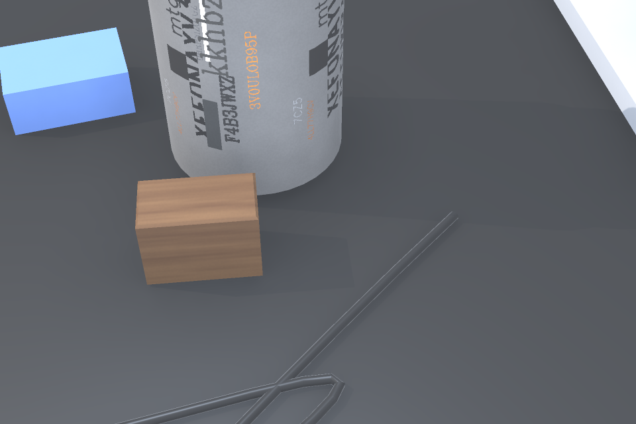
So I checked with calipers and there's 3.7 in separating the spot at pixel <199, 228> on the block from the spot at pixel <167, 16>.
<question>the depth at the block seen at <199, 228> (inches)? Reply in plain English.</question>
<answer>That's 15.8 in.</answer>
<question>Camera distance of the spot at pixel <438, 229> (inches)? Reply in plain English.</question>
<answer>It's 17.5 in away.</answer>
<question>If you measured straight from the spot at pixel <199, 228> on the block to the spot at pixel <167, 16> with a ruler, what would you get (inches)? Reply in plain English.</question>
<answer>The stated value is 3.7 in.</answer>
